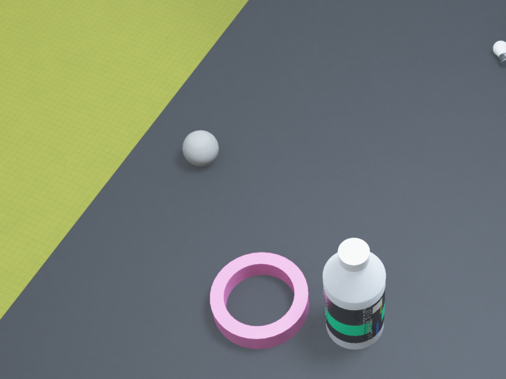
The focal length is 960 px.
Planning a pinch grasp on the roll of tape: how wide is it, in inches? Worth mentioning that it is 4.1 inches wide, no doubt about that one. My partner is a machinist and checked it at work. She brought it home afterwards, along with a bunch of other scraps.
4.1 inches.
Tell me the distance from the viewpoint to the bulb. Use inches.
48.8 inches.
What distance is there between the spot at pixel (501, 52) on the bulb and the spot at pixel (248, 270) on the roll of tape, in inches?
17.6 inches.
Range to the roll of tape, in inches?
41.7 inches.
